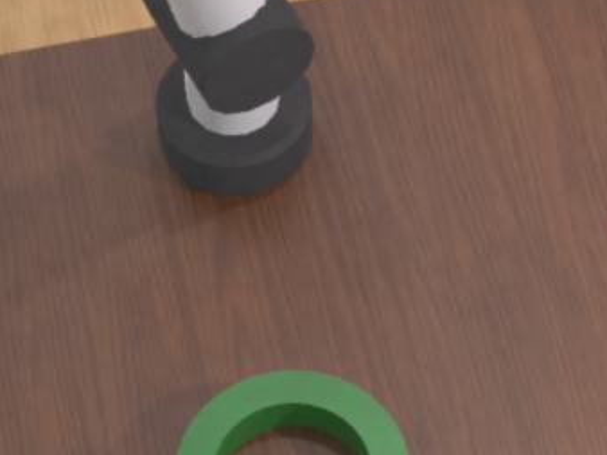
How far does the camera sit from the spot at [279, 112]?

1.4 meters.

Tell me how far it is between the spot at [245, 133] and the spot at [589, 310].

0.2 meters.

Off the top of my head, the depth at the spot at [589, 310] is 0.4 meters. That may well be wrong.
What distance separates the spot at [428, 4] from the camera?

1.5 meters.

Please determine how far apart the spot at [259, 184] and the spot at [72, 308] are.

0.1 meters.

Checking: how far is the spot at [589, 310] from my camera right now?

1.4 meters.

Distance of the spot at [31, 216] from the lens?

1.4 meters.

